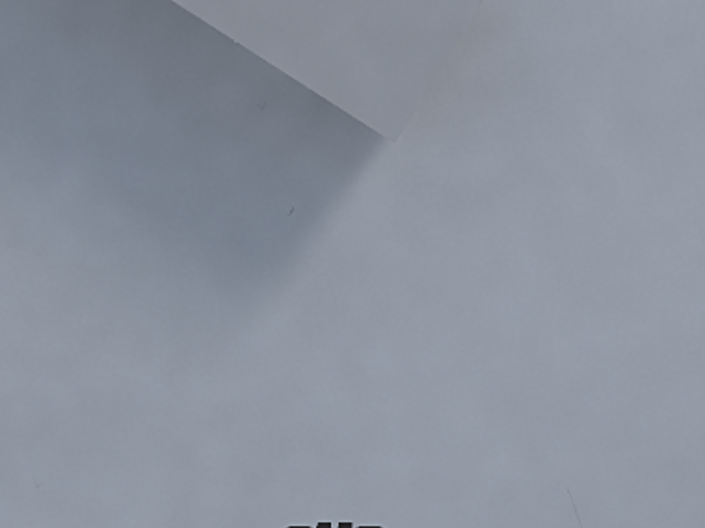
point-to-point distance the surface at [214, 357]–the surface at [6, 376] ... 52 millimeters
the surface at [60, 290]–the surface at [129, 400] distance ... 32 millimeters
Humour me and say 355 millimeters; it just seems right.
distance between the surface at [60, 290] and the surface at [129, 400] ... 32 millimeters
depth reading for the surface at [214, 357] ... 219 millimeters
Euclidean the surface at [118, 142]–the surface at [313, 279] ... 55 millimeters
